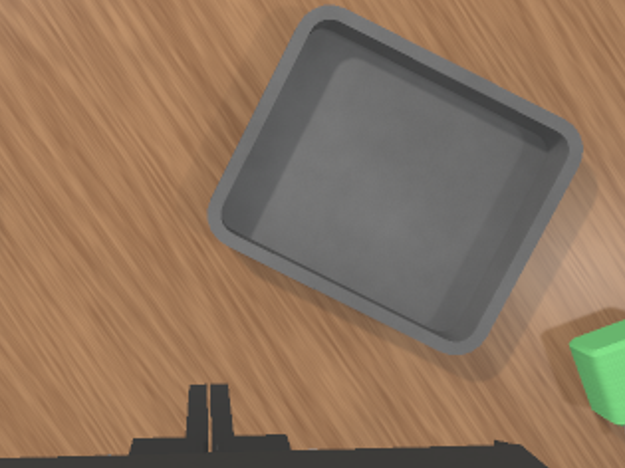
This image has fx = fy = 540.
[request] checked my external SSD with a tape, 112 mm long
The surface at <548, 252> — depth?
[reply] Roughly 305 mm from the viewpoint.
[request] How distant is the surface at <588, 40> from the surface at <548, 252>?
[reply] Straight line: 107 mm.
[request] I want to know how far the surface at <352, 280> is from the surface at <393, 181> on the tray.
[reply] Approximately 54 mm.
